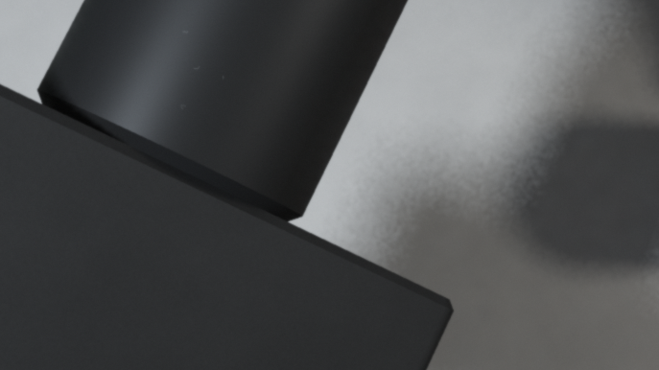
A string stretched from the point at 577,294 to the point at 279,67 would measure 14 inches.
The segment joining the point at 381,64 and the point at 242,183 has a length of 14 inches.
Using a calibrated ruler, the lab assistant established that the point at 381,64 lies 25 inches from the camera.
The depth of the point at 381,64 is 25 inches.
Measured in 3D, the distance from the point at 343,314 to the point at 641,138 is 15 inches.
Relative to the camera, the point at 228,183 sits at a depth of 10 inches.
